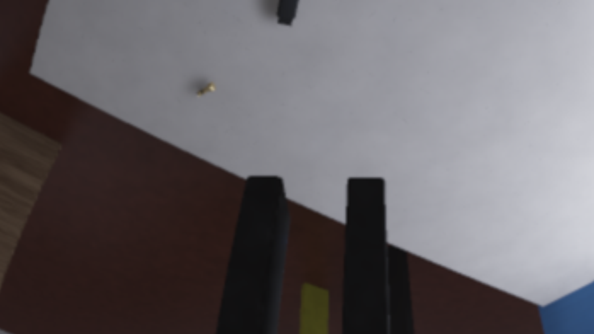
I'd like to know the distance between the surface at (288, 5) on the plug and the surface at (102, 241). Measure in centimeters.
200.6
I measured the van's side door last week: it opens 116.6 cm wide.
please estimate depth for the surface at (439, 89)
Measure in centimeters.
47.4
